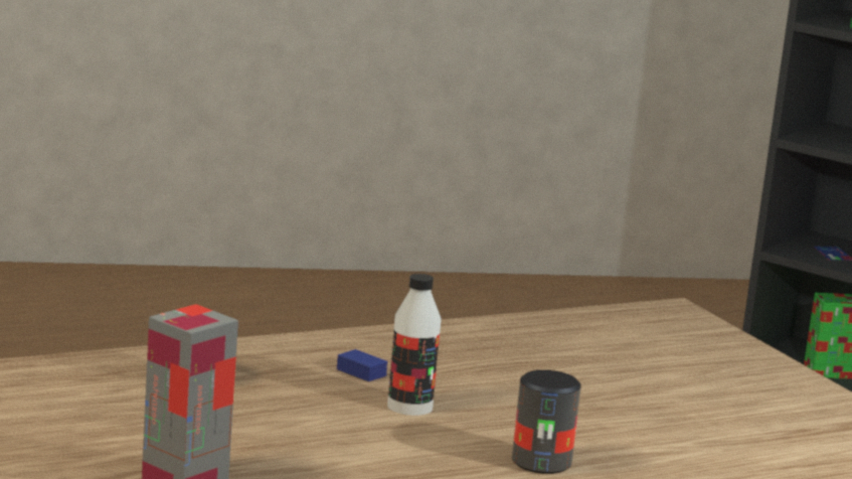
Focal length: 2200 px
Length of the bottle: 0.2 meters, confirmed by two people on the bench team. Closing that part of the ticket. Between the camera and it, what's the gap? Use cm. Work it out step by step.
Real size ≈ 20.0 cm (given)
Edge pixels: (409, 415), (422, 273)
Apparent size = √((422 - 409)² + (415 - 273)²) = 143 px
Distance = focal length × real size / apparent size = 2200 × 20.0 / 143 = 307.7 cm
